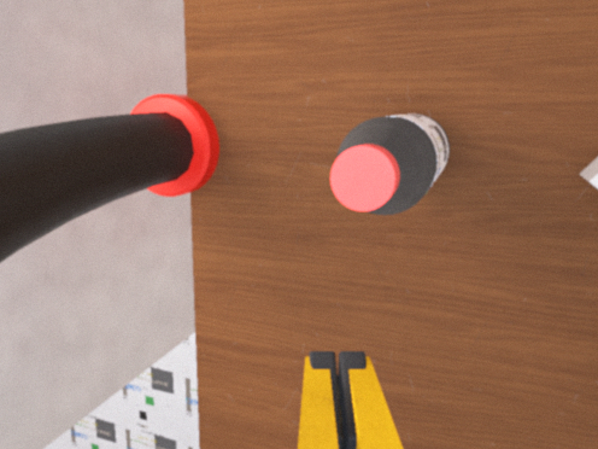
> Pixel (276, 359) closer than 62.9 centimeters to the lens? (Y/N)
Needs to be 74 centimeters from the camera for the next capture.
Y
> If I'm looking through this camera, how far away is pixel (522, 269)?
38.7 centimeters
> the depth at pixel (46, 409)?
73.3 centimeters
